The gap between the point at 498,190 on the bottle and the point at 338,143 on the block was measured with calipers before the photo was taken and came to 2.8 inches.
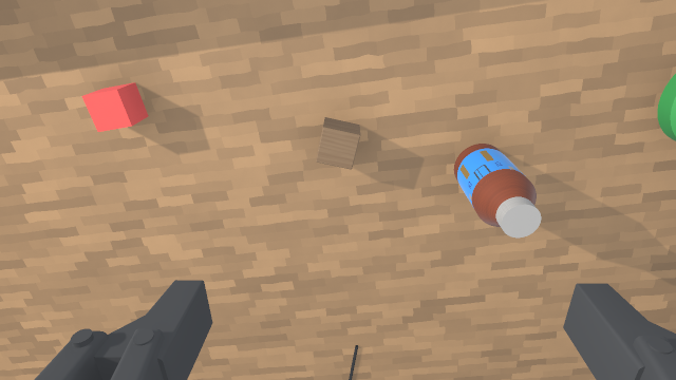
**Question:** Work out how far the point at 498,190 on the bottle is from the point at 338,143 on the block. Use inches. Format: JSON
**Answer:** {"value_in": 2.8}

